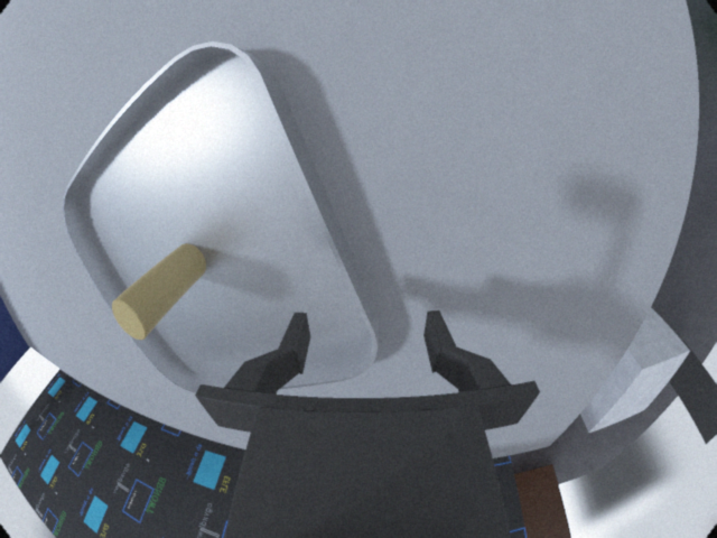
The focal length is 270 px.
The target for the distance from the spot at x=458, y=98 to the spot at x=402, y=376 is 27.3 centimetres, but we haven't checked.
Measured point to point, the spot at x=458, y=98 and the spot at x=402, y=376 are 20.7 centimetres apart.
